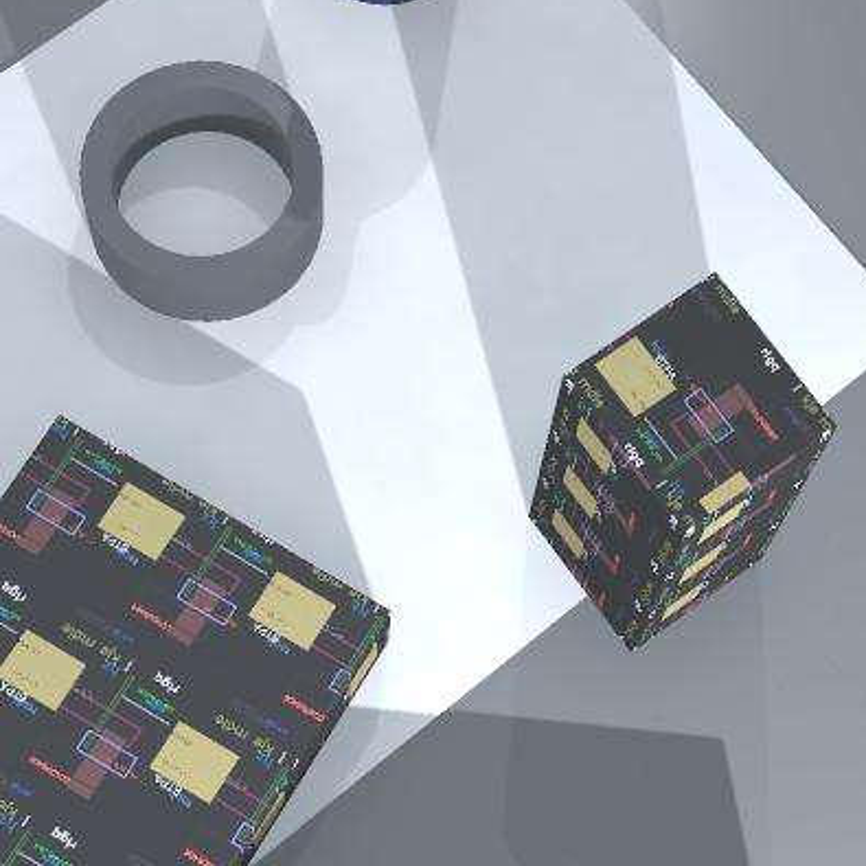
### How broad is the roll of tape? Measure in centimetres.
9.9 centimetres

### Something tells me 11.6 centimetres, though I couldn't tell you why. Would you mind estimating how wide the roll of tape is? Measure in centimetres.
9.9 centimetres

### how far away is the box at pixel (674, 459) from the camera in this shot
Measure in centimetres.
98.8 centimetres

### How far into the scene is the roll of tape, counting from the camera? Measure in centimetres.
118.9 centimetres

